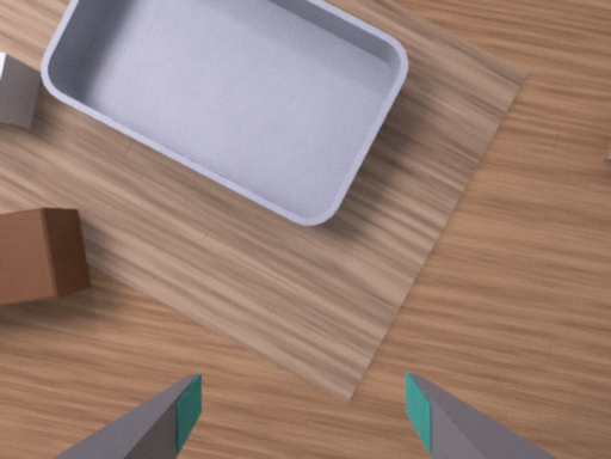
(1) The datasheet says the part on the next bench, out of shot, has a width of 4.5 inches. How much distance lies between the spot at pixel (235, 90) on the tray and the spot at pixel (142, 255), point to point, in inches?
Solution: 4.5 inches
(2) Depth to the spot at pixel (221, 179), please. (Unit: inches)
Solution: 10.3 inches
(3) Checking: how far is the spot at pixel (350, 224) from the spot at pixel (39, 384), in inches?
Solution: 8.5 inches
